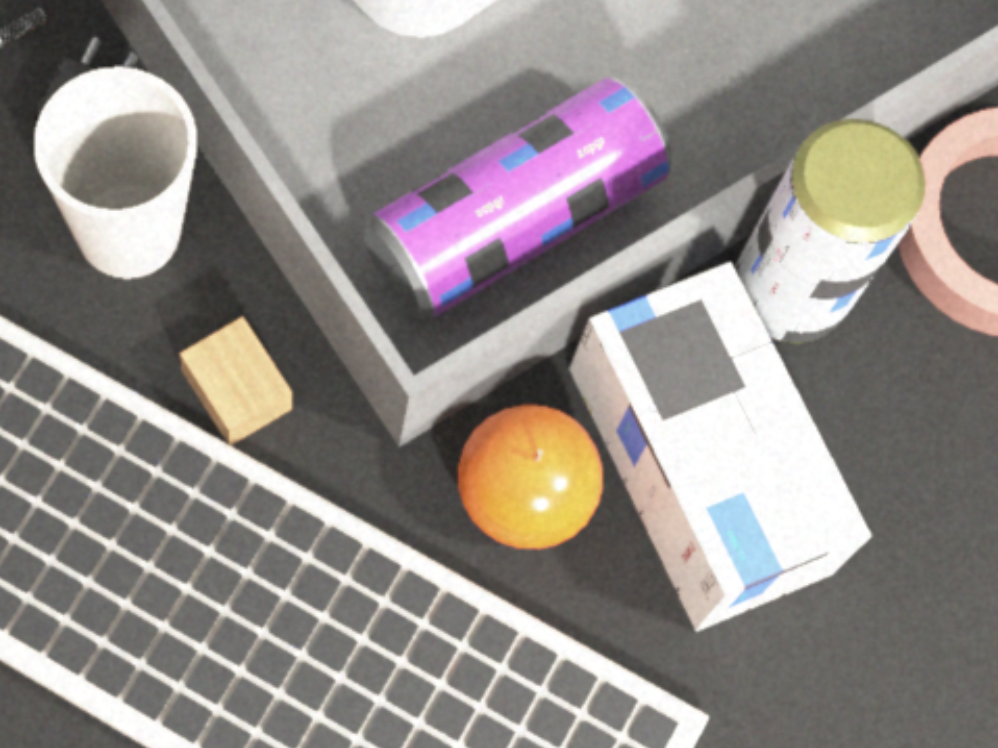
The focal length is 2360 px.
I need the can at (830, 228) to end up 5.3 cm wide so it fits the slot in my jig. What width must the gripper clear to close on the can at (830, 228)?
5.1 cm
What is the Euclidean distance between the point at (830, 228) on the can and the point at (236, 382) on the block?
26.1 cm
